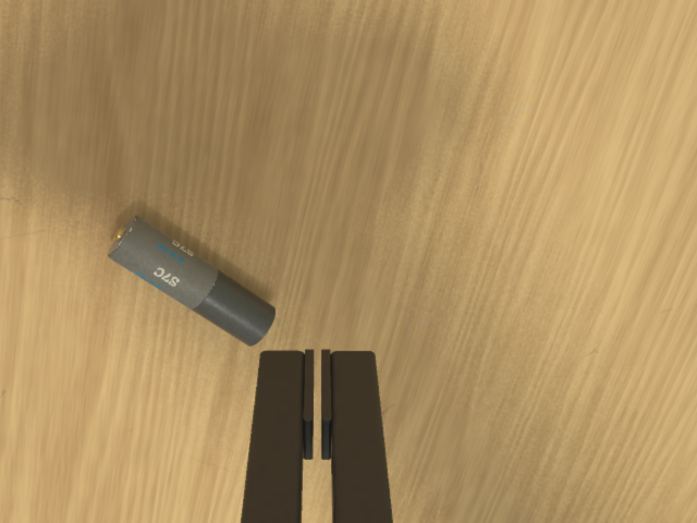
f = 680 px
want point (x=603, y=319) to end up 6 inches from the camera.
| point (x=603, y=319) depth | 10 inches |
